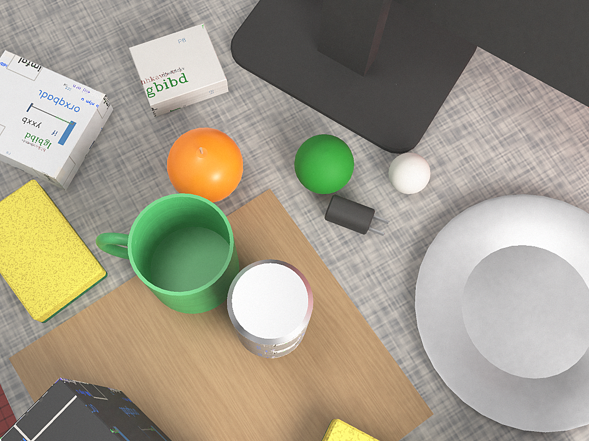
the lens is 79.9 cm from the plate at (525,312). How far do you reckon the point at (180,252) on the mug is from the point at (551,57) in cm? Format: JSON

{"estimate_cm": 44.7}

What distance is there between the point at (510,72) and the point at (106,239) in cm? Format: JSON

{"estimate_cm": 53.9}

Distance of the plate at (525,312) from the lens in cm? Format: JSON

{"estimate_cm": 79.9}

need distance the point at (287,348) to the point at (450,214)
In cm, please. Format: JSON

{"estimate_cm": 26.5}

